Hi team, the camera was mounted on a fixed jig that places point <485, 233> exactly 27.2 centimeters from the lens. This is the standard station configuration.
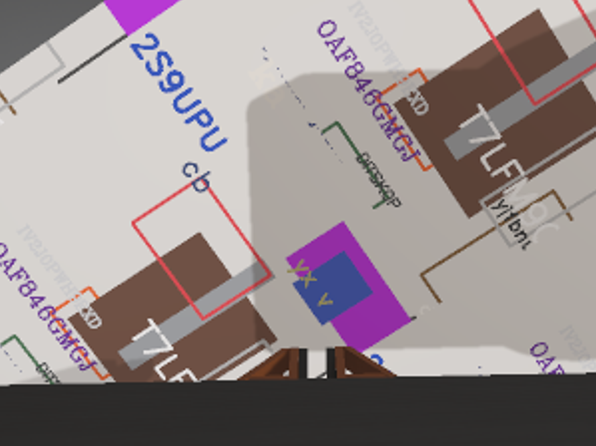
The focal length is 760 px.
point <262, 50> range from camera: 25.4 centimeters
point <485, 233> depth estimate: 27.2 centimeters
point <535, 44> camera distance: 25.3 centimeters
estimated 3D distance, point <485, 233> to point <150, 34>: 13.7 centimeters
